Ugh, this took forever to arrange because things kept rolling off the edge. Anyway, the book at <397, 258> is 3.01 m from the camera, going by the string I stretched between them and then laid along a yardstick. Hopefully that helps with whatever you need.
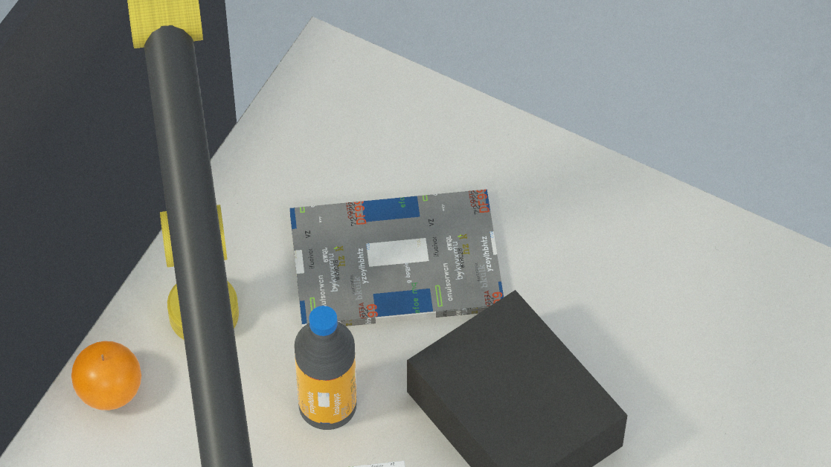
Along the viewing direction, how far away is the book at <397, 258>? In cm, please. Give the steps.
Distance ≈ 301.0 cm, as given
No estimate is needed, so the answer is 301.0 cm.
